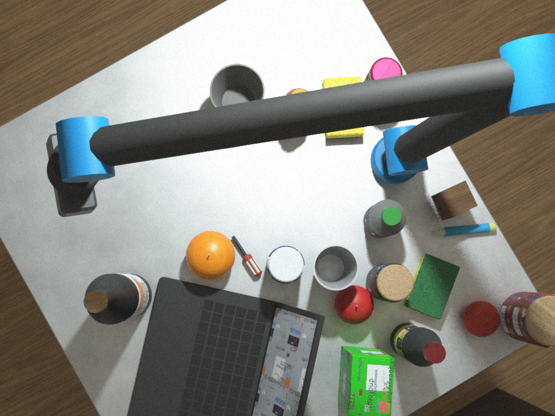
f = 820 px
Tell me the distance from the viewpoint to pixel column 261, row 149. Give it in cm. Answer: Looks like 144 cm.
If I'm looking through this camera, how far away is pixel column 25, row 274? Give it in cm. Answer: That's 142 cm.
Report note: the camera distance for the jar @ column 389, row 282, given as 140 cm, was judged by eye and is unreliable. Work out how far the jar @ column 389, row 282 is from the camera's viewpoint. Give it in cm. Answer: The depth is 130 cm.
